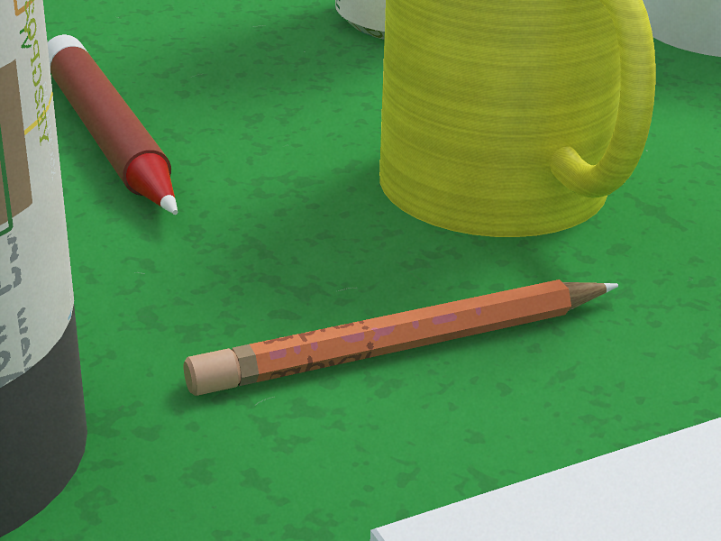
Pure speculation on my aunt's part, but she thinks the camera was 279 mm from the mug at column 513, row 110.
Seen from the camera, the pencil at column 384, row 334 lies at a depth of 367 mm.
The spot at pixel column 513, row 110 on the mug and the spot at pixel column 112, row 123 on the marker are 143 mm apart.
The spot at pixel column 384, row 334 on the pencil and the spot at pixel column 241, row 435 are 52 mm apart.
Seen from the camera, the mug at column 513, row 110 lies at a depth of 408 mm.
